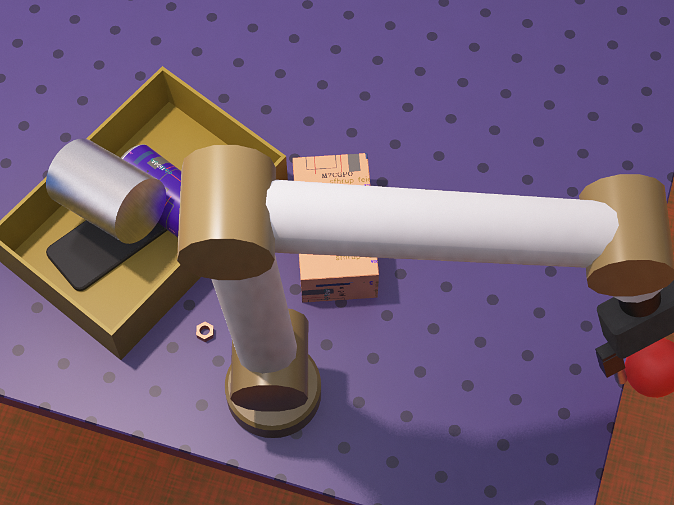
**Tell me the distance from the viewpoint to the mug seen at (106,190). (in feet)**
Roughly 5.2 feet

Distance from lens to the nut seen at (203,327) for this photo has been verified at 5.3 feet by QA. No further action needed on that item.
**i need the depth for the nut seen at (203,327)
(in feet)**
5.3 feet

